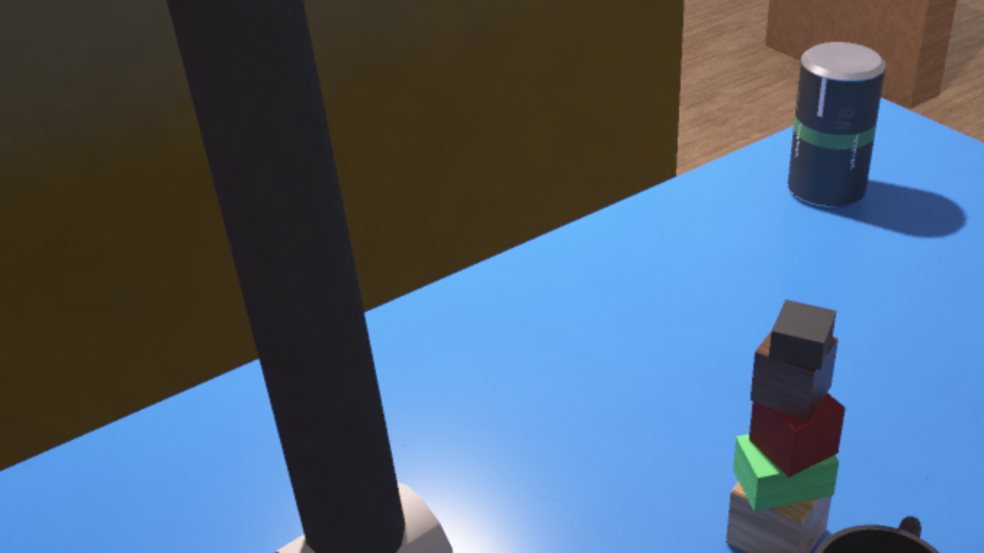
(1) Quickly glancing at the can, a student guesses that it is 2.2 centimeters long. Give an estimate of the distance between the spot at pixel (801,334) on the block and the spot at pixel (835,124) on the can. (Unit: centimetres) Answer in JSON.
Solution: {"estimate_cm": 38.2}
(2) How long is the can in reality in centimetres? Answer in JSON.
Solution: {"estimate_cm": 13.2}
